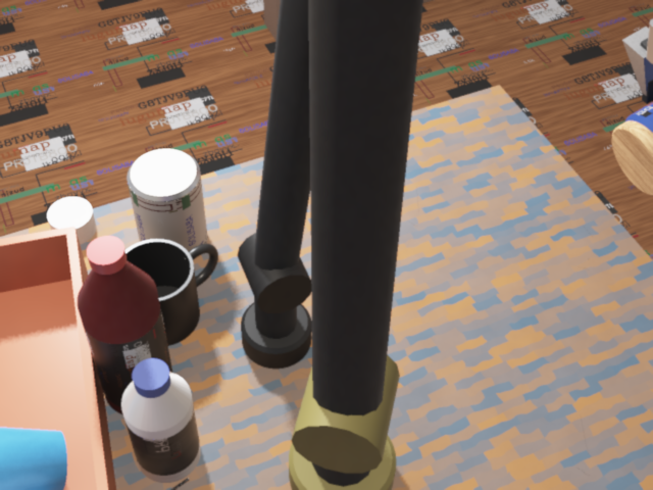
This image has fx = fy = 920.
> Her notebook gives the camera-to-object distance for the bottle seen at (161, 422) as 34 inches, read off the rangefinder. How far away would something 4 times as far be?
136 inches
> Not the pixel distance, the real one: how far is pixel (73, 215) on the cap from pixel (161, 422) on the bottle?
14.8 inches
